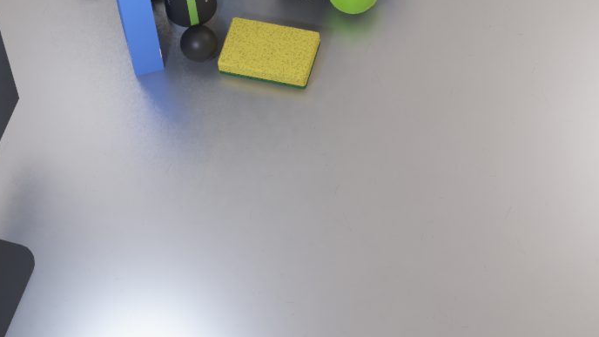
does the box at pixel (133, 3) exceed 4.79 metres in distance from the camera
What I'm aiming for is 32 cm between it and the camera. No.
